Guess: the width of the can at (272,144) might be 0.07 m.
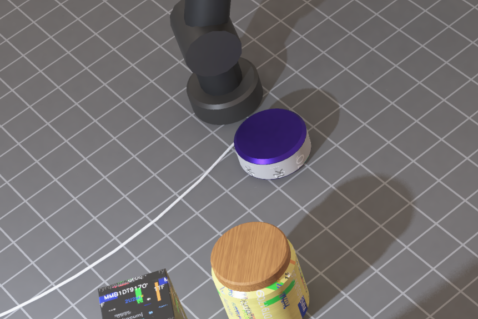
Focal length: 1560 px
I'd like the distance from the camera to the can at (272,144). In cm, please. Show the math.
Real size ≈ 8.3 cm
Edge pixels: (237, 155), (307, 132)
Size in pixels = √((307 - 237)² + (155 - 132)²) = 74 px
Distance = focal length · real size / size in pixels = 1560 · 8.3 / 74 = 175.0 cm
